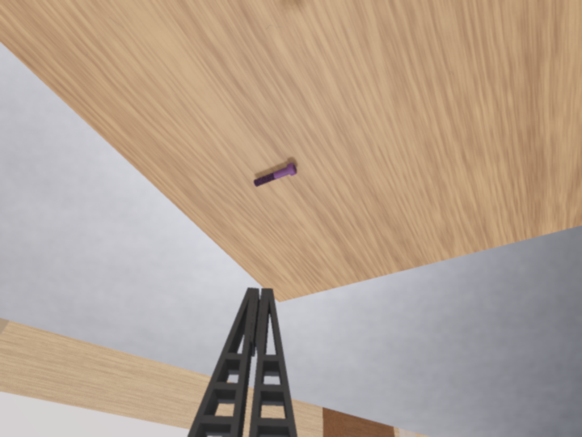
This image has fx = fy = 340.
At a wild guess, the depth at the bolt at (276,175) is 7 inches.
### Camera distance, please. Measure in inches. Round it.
8 inches

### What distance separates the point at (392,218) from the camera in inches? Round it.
9 inches

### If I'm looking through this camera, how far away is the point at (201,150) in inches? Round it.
8 inches

